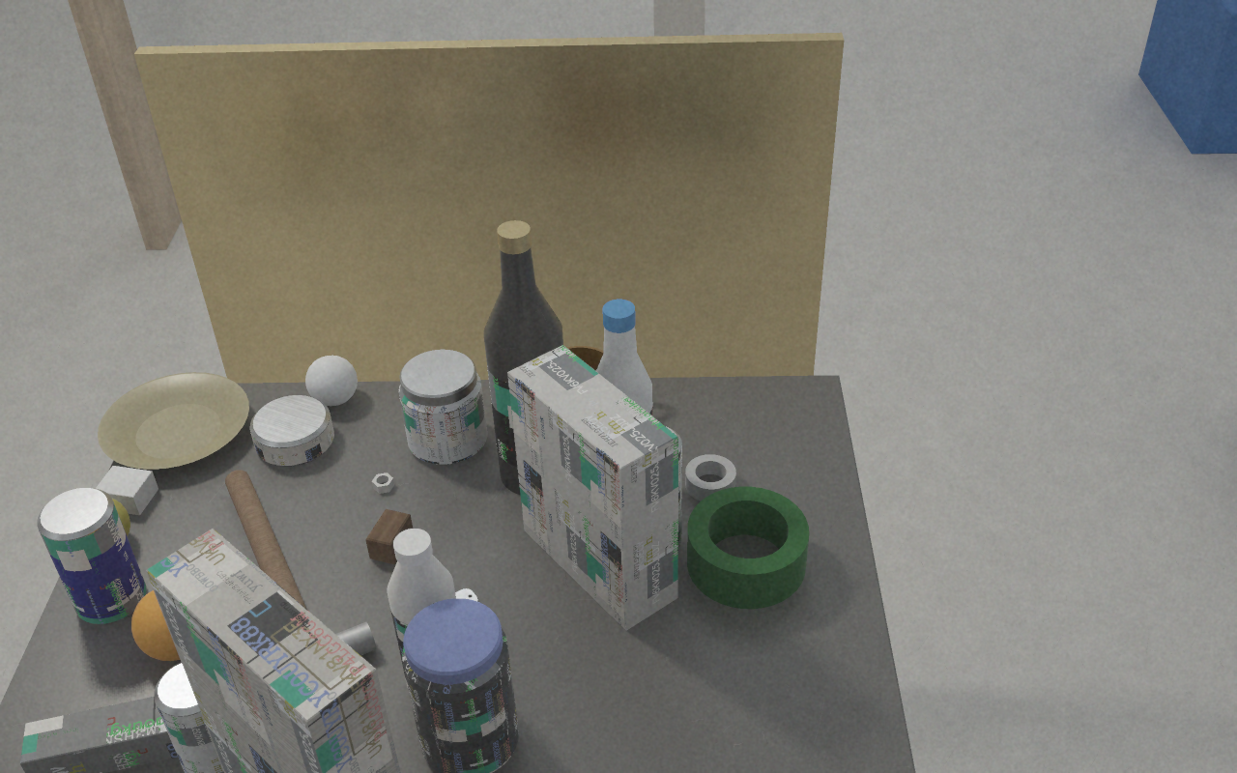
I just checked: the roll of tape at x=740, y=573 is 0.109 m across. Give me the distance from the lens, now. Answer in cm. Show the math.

Actual span: about 10.9 cm (your figure)
Opposite edges: (687, 547), (807, 547)
Apparent span = 807 - 687 = 120 px
Focal length: about 1280 px
Distance = focal length * actual span / apparent span = 1280 * 10.9 / 120 = 116.3 cm
